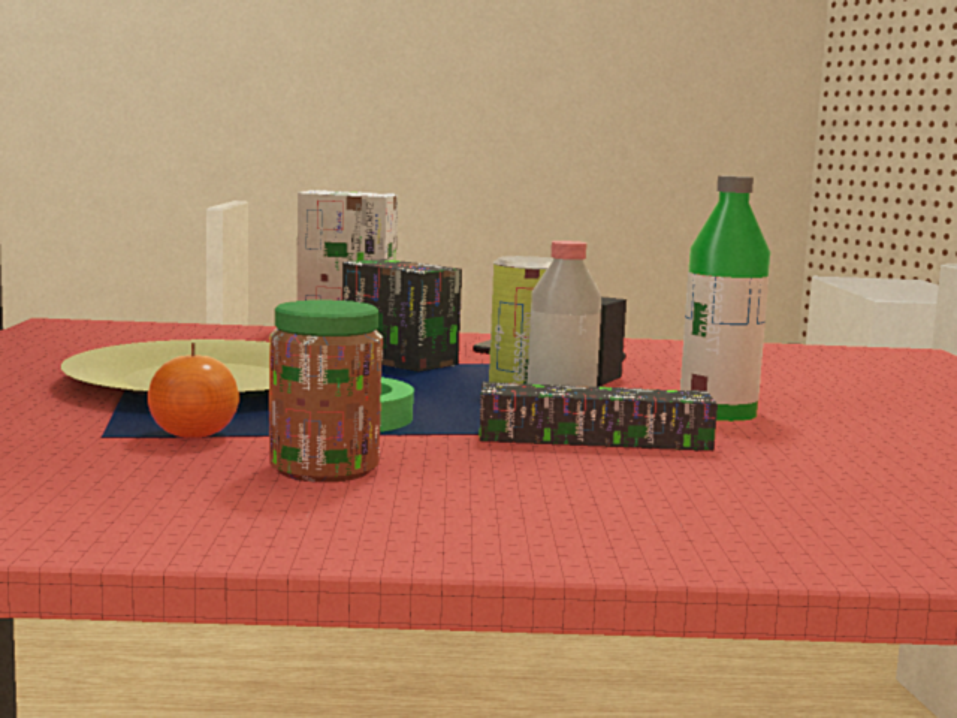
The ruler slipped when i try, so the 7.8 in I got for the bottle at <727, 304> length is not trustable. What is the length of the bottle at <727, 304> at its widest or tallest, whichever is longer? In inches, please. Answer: 8
